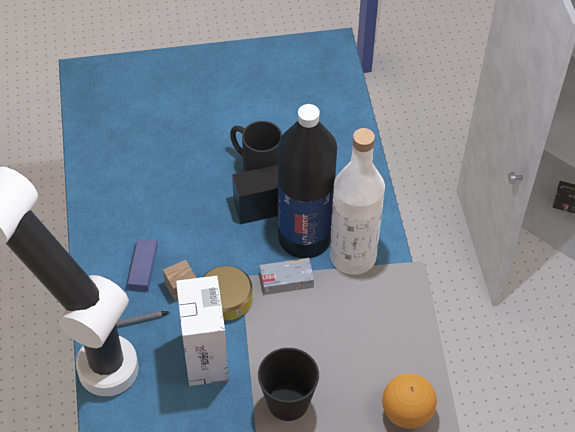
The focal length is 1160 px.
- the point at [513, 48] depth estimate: 2.4 meters
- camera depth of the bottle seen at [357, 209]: 1.7 meters
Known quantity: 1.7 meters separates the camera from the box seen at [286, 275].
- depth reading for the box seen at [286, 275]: 1.7 meters
